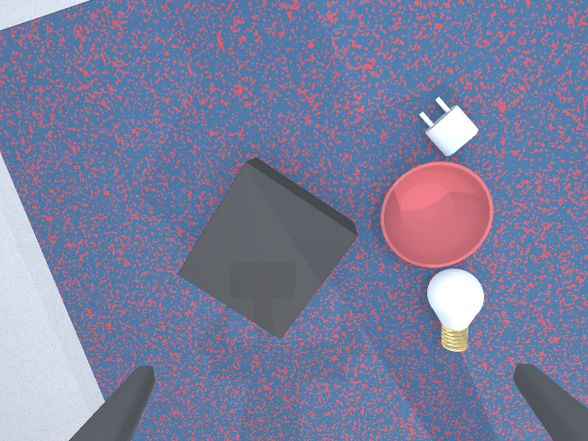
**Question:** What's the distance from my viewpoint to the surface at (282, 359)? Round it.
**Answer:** I'd say 44 centimeters.

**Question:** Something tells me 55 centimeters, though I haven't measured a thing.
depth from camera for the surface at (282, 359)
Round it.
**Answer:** Roughly 44 centimeters.

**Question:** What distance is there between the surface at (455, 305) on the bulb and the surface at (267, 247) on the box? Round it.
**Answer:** 19 centimeters or so.

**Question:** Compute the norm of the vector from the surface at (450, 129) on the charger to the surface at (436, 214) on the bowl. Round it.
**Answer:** Around 9 centimeters, point to point.

